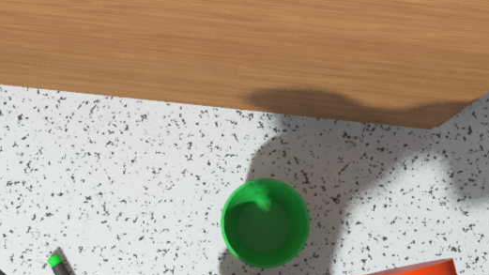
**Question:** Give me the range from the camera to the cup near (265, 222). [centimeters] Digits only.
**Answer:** 93.8

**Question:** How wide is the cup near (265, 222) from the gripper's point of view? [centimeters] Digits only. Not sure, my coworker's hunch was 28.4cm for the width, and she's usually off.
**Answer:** 8.7

